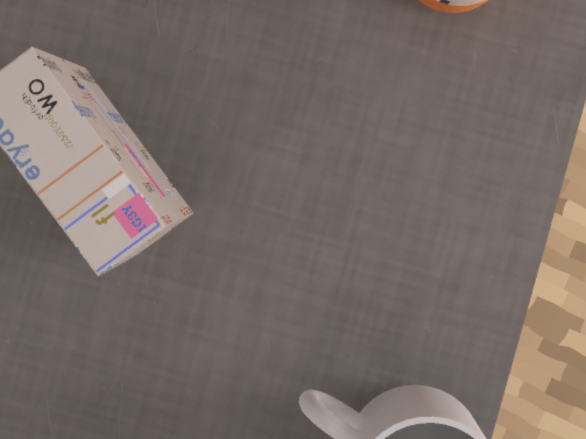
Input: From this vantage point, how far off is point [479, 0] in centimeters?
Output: 79.4
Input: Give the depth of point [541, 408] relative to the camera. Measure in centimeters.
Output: 85.9
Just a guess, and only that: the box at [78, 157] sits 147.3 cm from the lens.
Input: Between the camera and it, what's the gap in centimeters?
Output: 68.9
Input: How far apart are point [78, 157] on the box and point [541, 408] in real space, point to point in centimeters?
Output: 31.5
